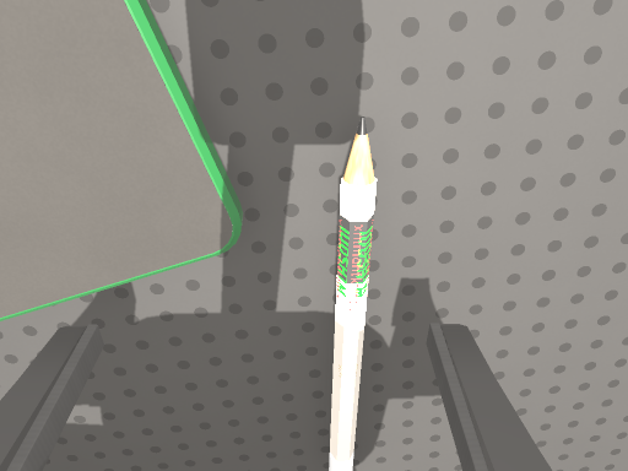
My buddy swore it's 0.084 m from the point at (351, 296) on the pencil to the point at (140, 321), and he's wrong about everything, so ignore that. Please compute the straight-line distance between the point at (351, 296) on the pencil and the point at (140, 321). Somewhere around 0.063 m.
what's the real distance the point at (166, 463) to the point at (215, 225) They're about 0.111 m apart.
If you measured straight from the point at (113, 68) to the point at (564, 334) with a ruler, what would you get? ~0.147 m
